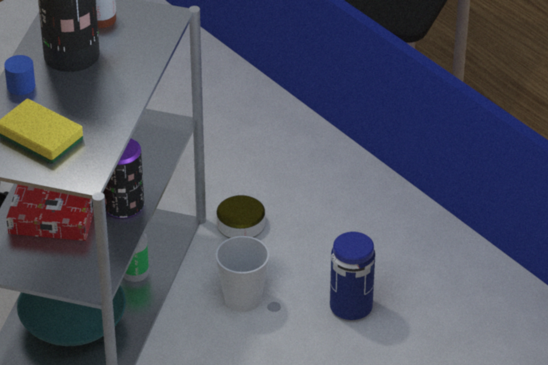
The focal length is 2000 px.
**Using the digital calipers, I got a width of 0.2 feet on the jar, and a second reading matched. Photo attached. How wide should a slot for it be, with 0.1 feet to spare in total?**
0.3 feet

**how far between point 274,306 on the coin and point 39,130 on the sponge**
roughly 1.7 feet

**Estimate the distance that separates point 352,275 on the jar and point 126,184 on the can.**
roughly 1.2 feet

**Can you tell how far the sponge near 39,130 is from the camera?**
roughly 8.5 feet

